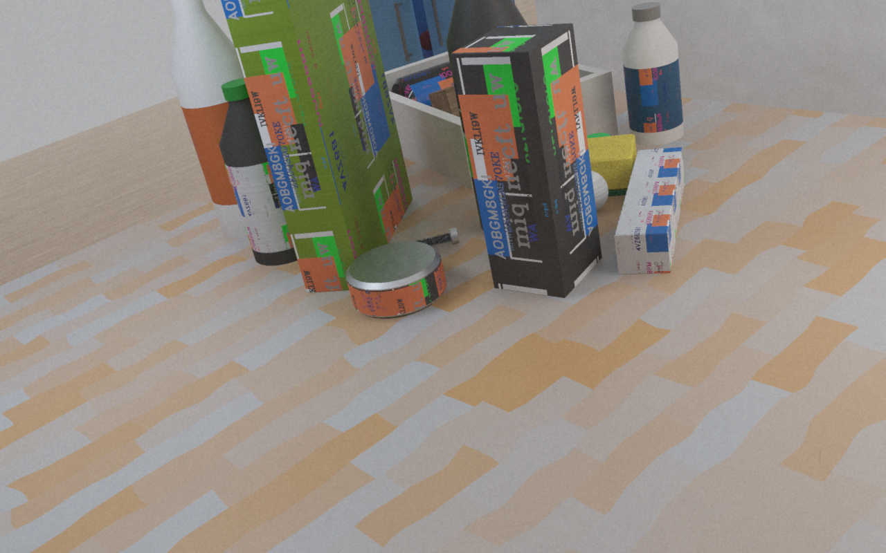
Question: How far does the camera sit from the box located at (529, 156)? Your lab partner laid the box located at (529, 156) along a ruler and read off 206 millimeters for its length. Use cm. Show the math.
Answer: Physical size ≈ 20.6 cm (as stated)
Opposite edges: (510, 26), (543, 294)
Size in pixels = √((543 − 510)² + (294 − 26)²) = 270 px
Focal length ≈ 920 px
Distance from the camera = focal length × physical size ÷ size in pixels = 920 × 20.6 ÷ 270 = 70.2 cm
